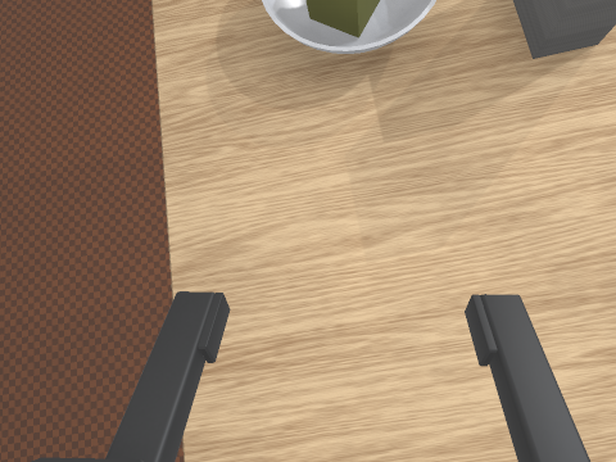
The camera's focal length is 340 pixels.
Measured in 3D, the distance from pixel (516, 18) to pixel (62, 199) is 141.5 cm.
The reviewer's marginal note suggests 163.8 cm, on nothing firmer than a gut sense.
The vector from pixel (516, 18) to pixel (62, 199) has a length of 141.5 cm.
